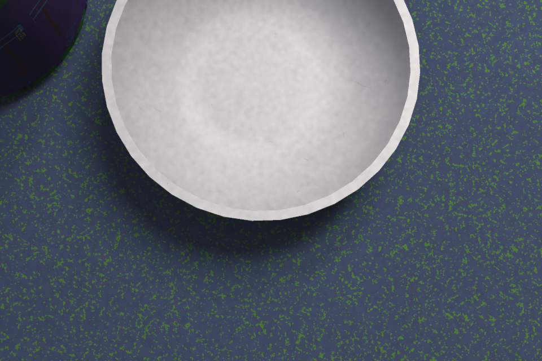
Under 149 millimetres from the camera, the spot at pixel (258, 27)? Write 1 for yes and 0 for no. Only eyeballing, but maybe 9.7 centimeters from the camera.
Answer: 0
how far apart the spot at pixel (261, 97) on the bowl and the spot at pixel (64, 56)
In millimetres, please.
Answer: It comes to 67 millimetres.
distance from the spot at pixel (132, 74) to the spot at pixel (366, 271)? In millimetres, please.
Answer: roughly 100 millimetres
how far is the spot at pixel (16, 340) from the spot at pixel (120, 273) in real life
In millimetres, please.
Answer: Estimated: 40 millimetres.
